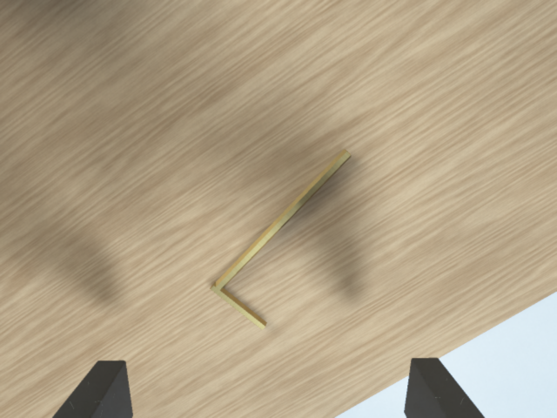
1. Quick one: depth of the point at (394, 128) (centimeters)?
13
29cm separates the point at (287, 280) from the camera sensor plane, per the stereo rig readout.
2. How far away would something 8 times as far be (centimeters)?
232
